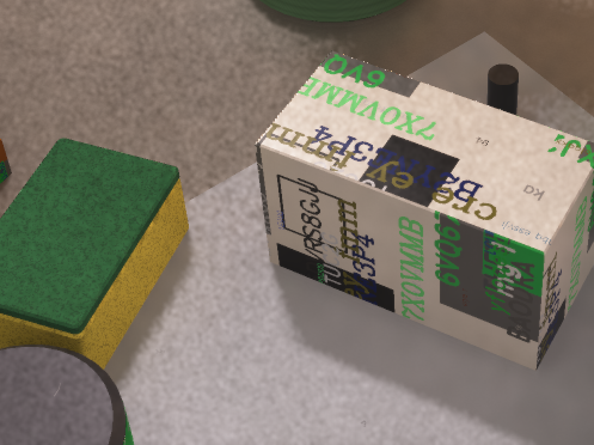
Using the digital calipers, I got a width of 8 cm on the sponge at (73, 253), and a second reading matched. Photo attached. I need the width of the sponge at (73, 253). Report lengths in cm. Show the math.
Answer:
Real size ~ 8.0 cm (as stated)
No estimate is needed, so the answer is 8.0 cm.
